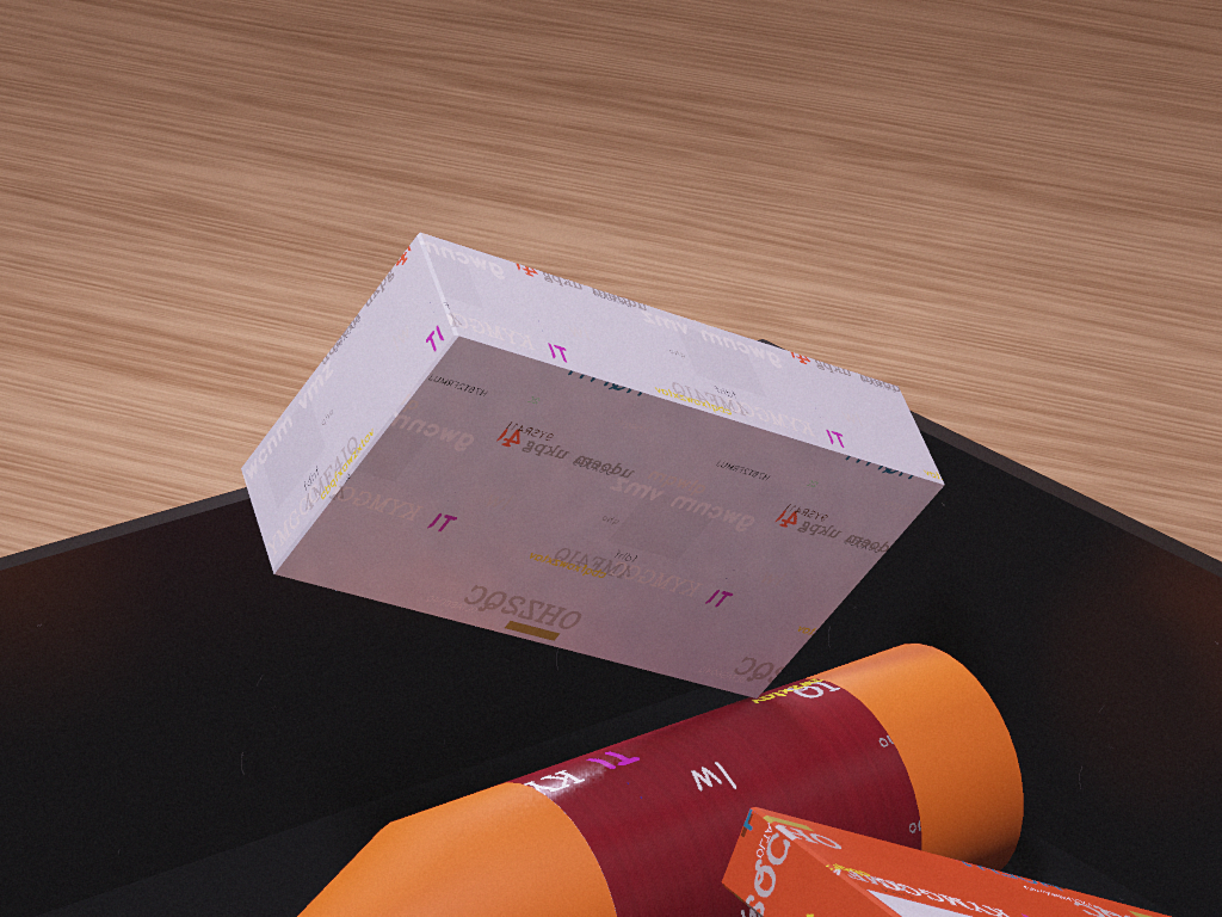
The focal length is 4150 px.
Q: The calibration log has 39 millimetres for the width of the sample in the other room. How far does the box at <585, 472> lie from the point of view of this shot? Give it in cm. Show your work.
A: Actual size ≈ 10.3 cm
Edges: (539, 641), (647, 306)
Size in pixels = √((647 - 539)² + (641 - 306)²) = 352 px
Depth = focal length · actual size / size in pixels = 4150 · 10.3 / 352 = 121.4 cm
